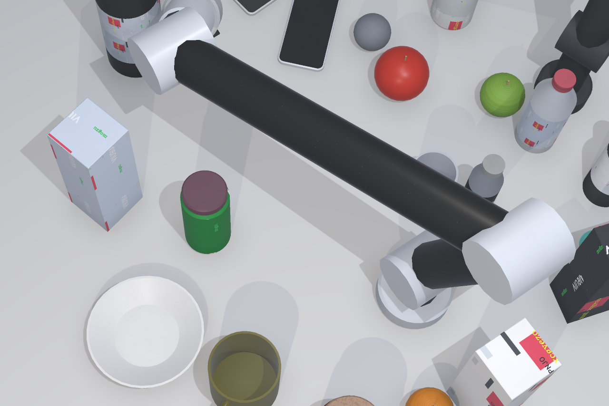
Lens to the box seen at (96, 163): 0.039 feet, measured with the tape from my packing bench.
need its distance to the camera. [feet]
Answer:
0.039 feet can't be right. It looks like about 4.3 feet.
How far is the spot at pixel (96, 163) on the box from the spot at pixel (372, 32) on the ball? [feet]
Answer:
1.6 feet
